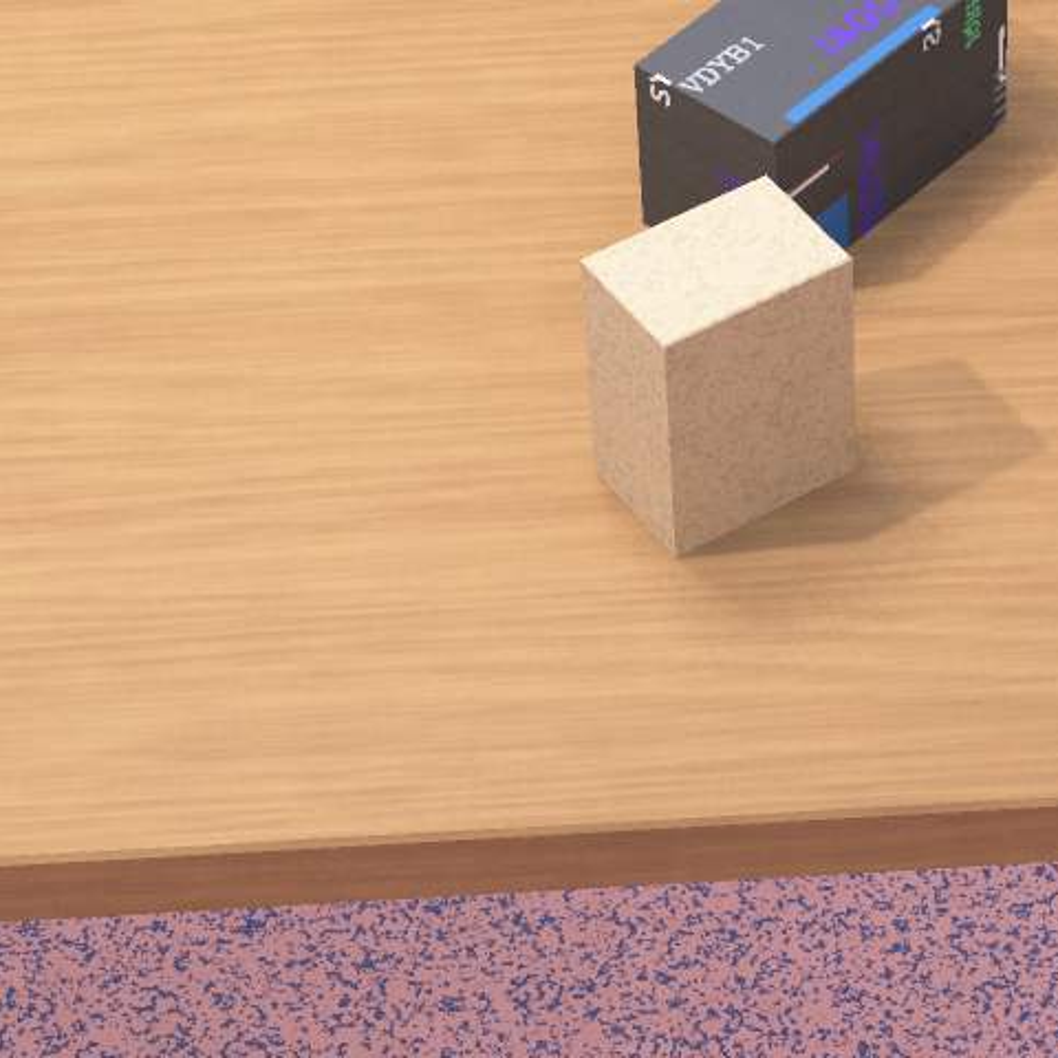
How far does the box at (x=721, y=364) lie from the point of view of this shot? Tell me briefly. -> It's about 1.46 m away.
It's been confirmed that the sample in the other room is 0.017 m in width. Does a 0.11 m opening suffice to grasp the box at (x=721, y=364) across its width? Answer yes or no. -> yes
